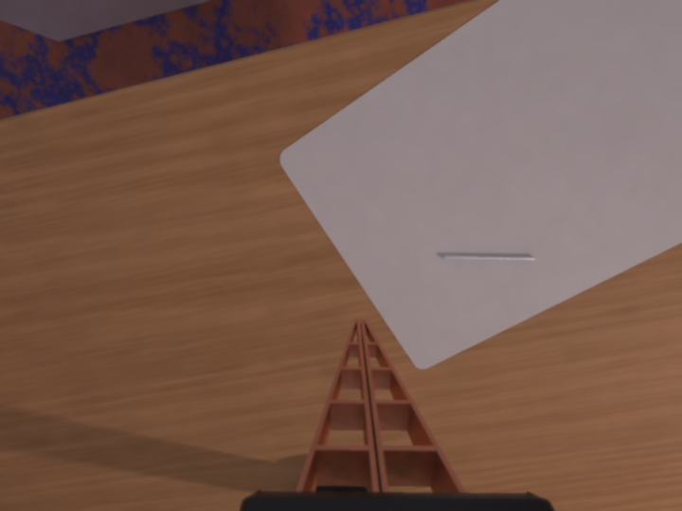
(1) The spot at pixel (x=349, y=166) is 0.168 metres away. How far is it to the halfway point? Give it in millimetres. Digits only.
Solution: 84
